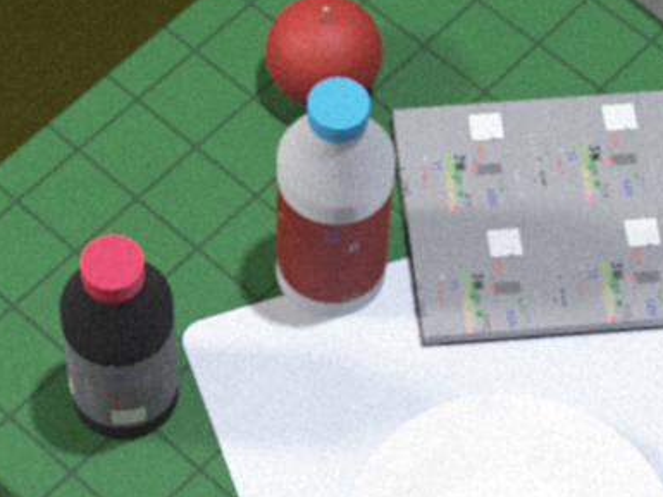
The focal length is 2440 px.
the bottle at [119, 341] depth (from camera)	1.183 meters
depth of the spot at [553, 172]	1.342 meters
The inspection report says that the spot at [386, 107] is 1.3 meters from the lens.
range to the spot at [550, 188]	1.263 meters
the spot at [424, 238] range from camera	1.246 meters
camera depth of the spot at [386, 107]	1.3 meters
